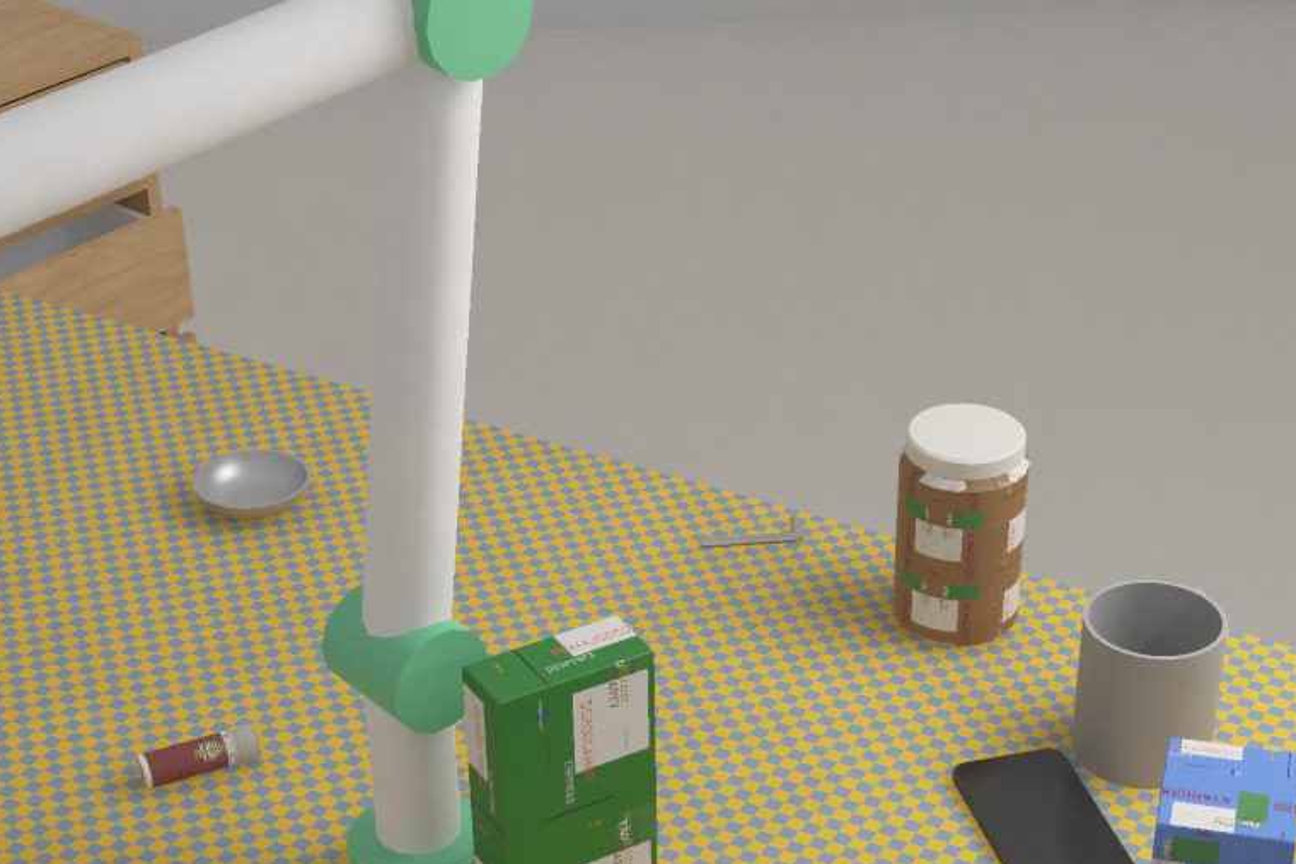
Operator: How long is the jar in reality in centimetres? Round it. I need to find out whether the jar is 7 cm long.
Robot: 15 cm
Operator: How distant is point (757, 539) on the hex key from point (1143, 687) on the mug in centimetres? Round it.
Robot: 35 cm
